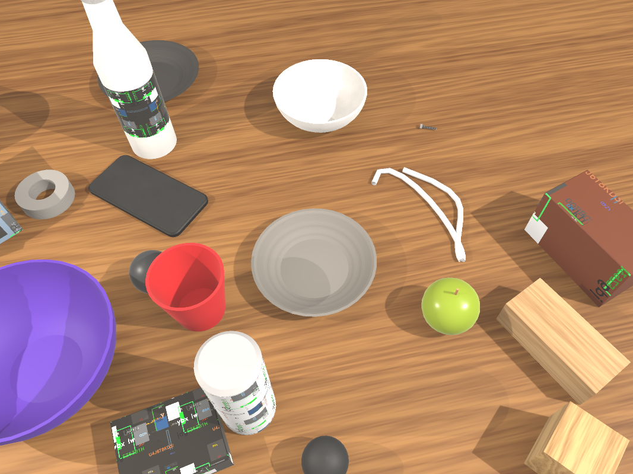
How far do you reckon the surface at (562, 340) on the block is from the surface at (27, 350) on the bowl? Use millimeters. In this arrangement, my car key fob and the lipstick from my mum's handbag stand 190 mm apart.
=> 545 mm
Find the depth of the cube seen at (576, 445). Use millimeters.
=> 441 mm
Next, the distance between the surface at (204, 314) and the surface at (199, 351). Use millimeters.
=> 111 mm
